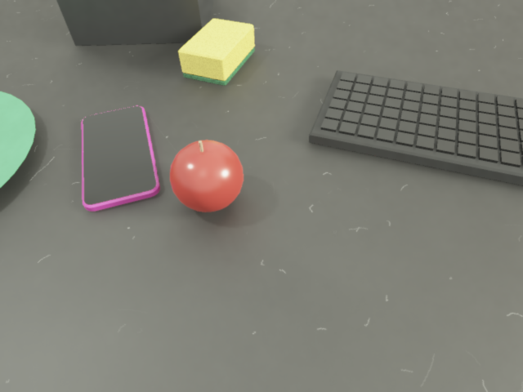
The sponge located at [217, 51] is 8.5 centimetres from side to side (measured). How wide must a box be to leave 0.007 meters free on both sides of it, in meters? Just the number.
0.099
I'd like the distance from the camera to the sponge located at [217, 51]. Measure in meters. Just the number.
0.437
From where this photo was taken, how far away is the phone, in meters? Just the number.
0.363
